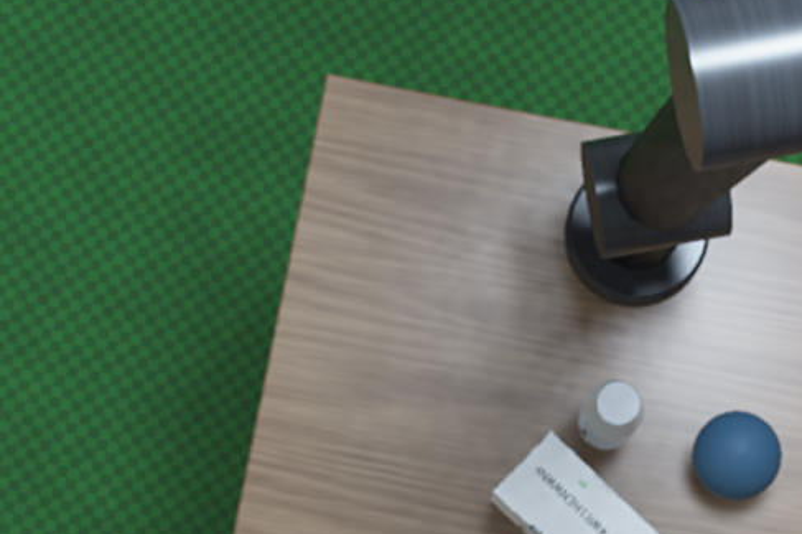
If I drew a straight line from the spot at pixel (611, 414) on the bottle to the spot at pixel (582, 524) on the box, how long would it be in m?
0.09
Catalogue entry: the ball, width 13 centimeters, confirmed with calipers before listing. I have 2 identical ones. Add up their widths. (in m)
0.26
